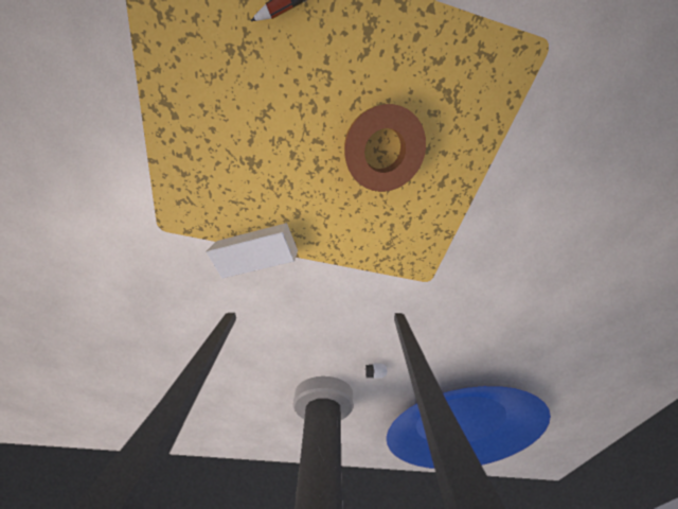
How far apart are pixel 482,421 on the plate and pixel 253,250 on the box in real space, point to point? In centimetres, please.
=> About 46.7 cm.
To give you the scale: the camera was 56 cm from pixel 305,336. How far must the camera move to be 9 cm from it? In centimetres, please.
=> 47 cm.
